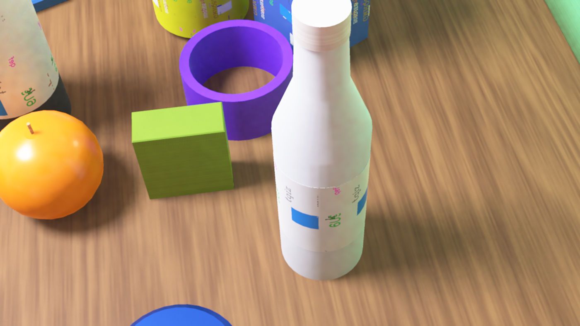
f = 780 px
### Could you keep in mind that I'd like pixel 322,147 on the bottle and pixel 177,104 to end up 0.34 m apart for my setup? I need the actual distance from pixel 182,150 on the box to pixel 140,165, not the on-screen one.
0.03 m

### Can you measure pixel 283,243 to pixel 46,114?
0.2 m

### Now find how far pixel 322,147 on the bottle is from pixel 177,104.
0.25 m

